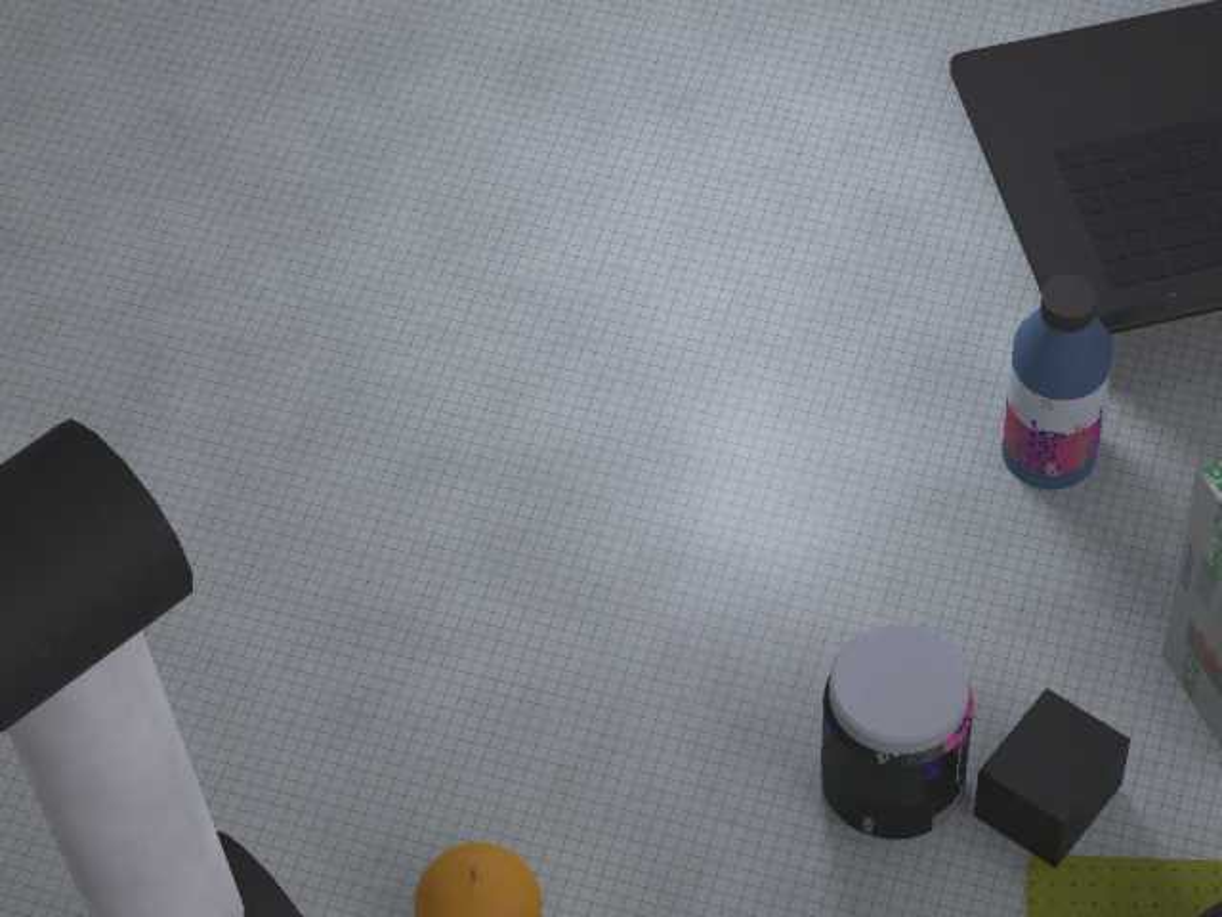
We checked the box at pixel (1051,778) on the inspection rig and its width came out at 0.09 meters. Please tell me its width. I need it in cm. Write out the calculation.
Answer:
Real size ≈ 9.0 cm (your figure)
So the width is 9.0 cm.
